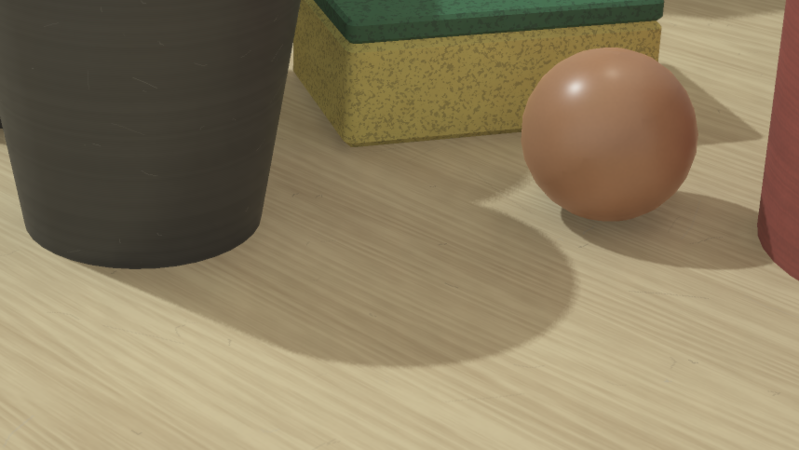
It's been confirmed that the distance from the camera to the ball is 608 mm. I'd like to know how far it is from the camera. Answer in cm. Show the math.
Depth: about 60.8 cm (from the question)
Answer: 60.8 cm
